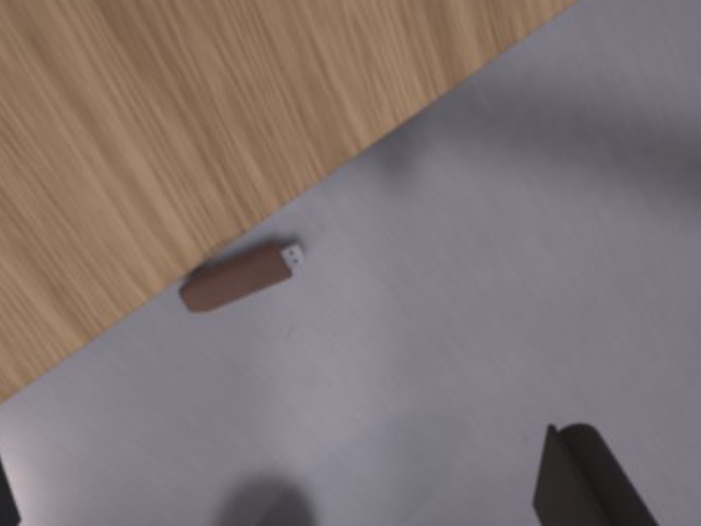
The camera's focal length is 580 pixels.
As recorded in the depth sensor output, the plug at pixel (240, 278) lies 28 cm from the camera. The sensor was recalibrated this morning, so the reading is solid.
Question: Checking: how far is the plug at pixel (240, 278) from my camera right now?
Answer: 28 cm

